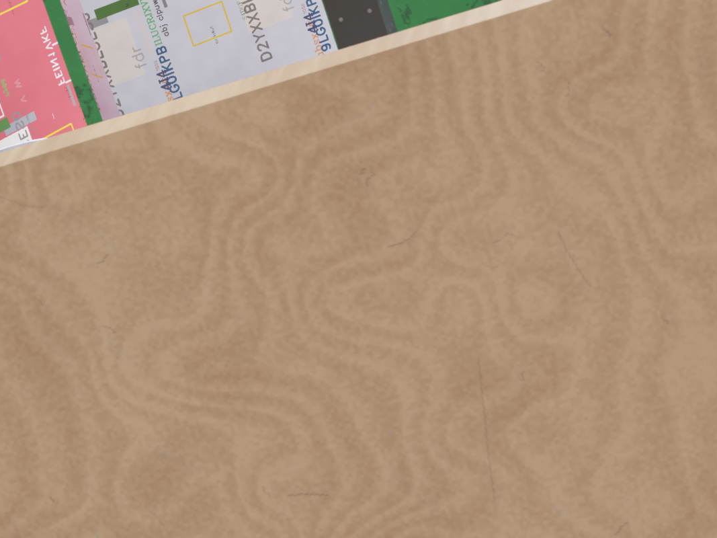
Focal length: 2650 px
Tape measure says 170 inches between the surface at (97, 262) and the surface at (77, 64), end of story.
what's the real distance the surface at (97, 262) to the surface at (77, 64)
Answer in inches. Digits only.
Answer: 170
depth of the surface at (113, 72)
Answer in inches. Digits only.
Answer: 66.4
